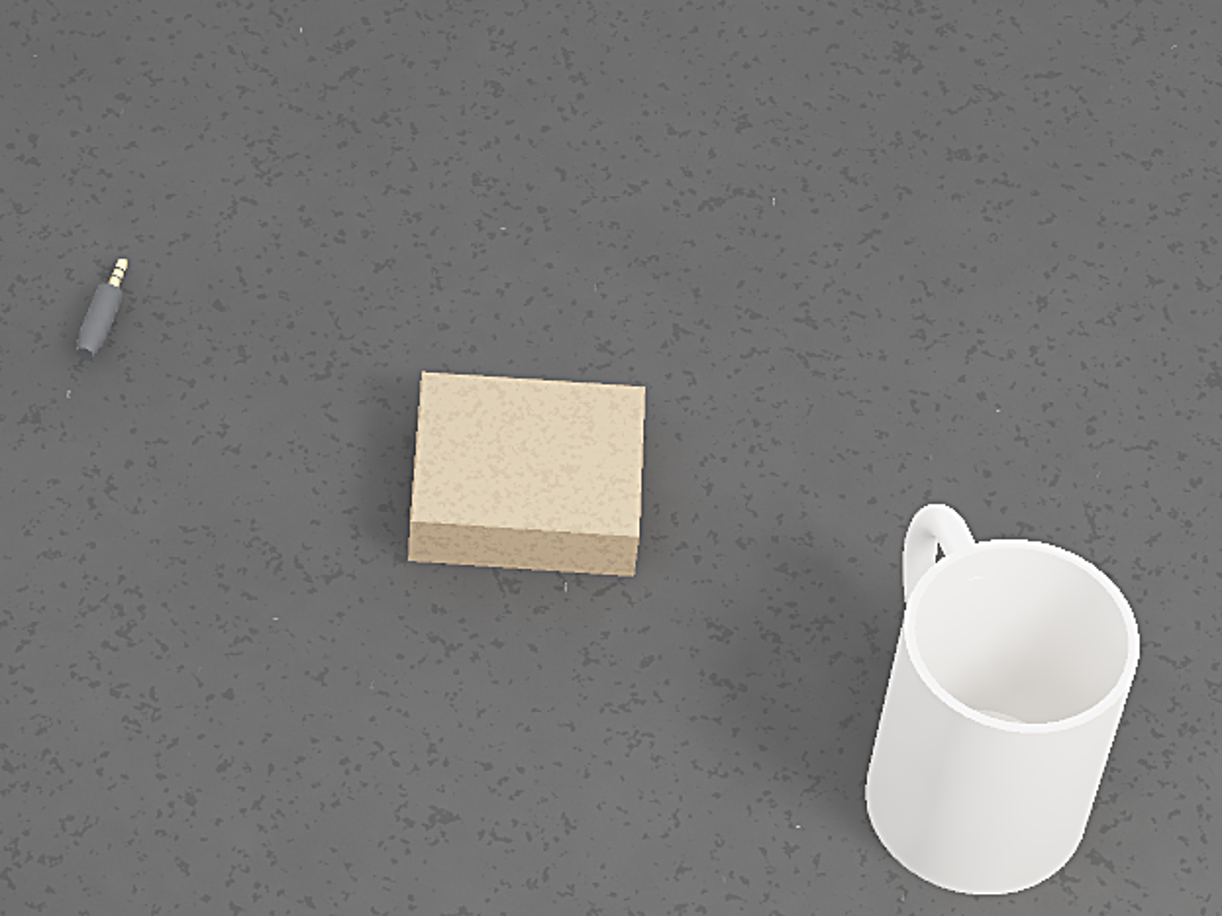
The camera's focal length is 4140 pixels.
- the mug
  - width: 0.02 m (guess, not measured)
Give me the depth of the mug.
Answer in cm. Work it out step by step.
Real size ≈ 6.6 cm
Edge pixels: (891, 679), (1108, 748)
Apparent size = √((1108 − 891)² + (748 − 679)²) = 228 px
Distance = focal length × real size ÷ apparent size = 4140 × 6.6 ÷ 228 = 119.8 cm
